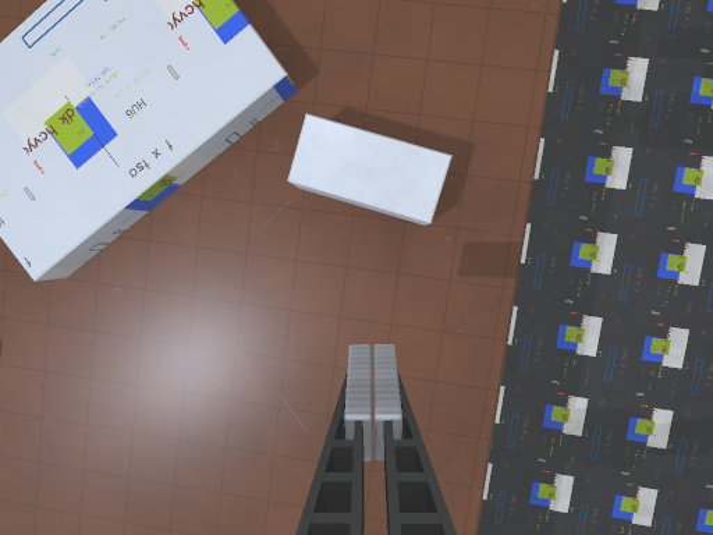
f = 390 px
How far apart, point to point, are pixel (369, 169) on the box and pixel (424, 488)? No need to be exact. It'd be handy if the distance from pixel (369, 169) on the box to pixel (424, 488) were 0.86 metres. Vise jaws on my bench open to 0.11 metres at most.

~0.12 metres

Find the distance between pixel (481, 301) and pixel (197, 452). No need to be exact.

~0.17 metres

